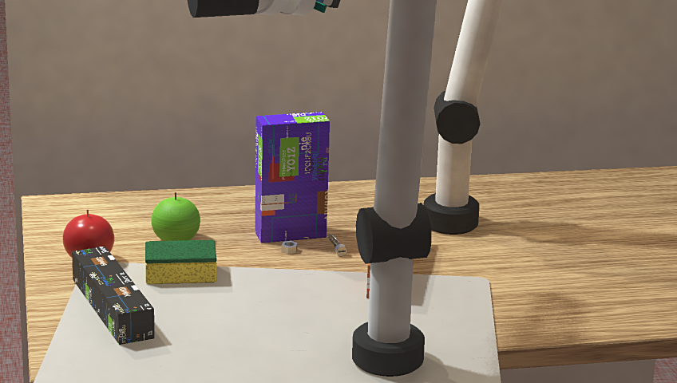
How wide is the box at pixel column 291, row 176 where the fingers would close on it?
Around 0.1 m
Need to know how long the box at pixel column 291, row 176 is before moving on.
Around 0.17 m
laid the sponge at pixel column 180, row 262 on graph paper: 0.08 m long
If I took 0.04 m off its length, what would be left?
0.04 m
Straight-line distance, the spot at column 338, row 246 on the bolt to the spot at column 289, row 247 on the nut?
Around 0.06 m
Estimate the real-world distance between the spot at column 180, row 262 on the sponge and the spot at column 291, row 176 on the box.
Around 0.19 m
